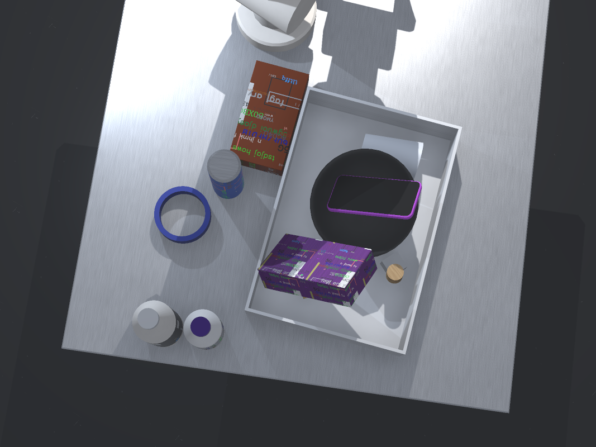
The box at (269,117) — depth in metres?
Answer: 1.58 m
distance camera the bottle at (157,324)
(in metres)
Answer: 1.37 m
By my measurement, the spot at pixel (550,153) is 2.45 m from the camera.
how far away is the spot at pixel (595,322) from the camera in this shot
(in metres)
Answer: 2.38 m
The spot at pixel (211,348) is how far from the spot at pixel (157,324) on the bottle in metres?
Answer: 0.19 m
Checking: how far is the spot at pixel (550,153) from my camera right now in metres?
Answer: 2.45 m
